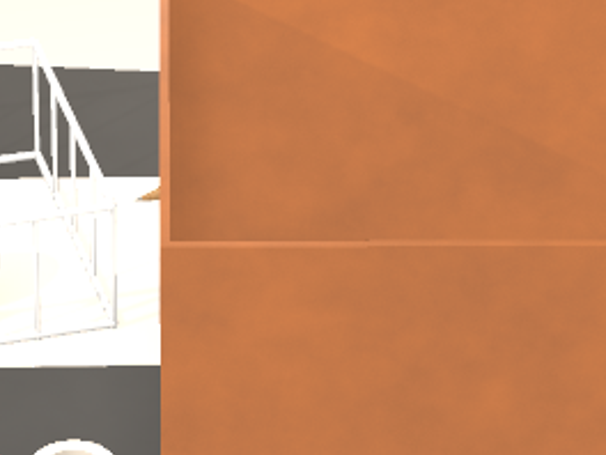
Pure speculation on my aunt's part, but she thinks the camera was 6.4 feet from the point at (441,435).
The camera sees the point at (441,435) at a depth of 6.6 feet.
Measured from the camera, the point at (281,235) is 7.5 feet away.
